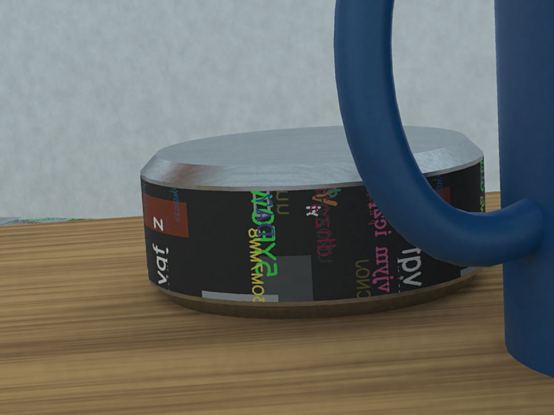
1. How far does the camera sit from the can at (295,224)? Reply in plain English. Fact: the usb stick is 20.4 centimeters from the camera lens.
The camera is separated from the can at (295,224) by 28.8 centimeters.
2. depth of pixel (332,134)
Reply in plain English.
The distance between the lens and pixel (332,134) is 34.4 centimeters.
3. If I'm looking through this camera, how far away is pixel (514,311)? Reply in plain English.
Pixel (514,311) is at a depth of 25.3 centimeters.
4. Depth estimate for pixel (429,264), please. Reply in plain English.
The distance from the camera to pixel (429,264) is 29.7 centimeters.
